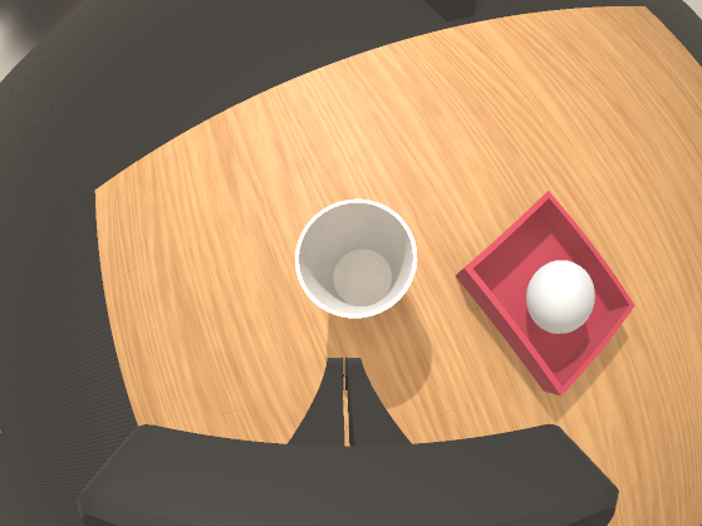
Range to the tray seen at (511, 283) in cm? About 30.3 cm from the camera.
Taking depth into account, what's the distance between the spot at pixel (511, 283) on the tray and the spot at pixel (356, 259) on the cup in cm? About 15.7 cm apart.
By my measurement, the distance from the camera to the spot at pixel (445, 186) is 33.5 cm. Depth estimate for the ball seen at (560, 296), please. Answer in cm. Depth: 23.5 cm.
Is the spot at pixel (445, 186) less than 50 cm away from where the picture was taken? Yes
